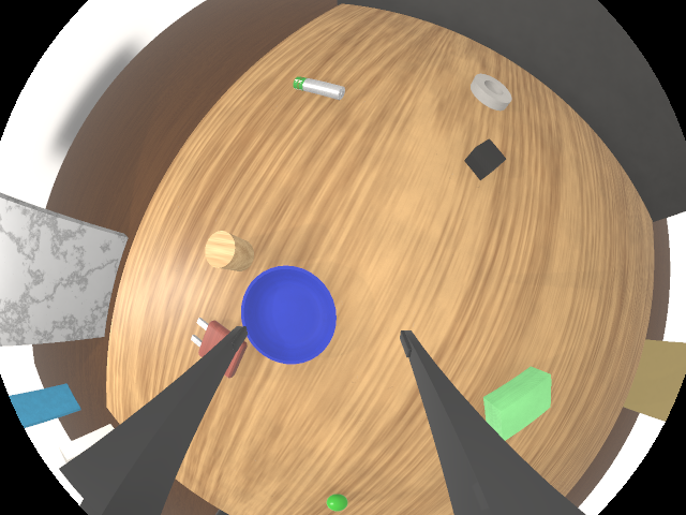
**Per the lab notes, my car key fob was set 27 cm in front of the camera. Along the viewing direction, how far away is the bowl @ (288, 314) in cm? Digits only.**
19.4

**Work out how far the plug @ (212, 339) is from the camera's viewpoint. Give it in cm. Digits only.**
18.4

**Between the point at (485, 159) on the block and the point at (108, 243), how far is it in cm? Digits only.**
152.9

